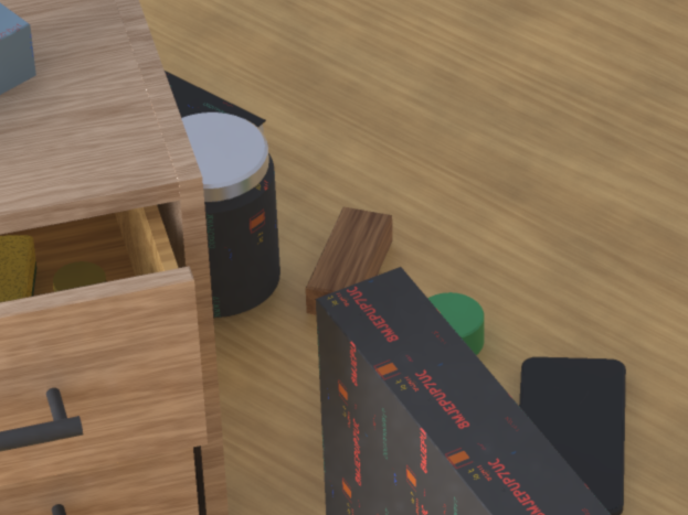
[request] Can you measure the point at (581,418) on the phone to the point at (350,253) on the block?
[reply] A string stretched from the point at (581,418) on the phone to the point at (350,253) on the block would measure 0.21 m.
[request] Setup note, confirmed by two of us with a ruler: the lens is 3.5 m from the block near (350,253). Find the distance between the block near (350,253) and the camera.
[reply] The block near (350,253) has a depth from the camera of 3.5 m.
